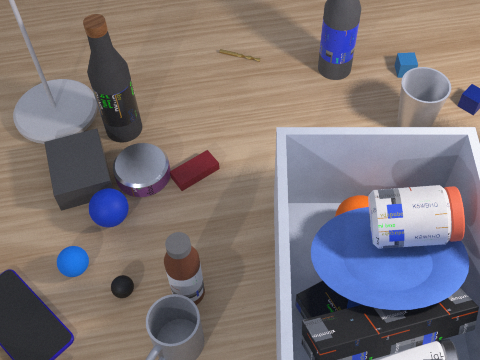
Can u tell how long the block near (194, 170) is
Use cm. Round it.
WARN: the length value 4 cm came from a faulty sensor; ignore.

7

